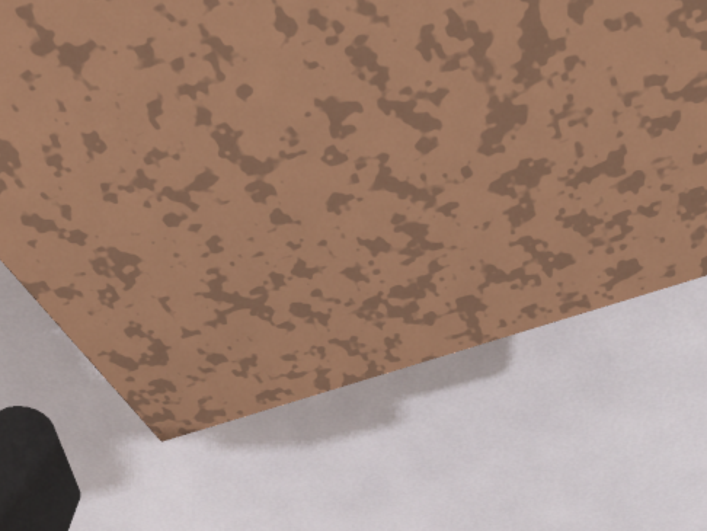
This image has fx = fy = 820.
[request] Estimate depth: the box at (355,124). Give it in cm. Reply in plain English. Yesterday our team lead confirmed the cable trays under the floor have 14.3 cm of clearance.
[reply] The camera is 9.1cm from the box at (355,124).
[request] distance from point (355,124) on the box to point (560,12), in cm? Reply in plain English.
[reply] 2.5cm
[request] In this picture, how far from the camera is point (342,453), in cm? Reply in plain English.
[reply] About 18.1cm.
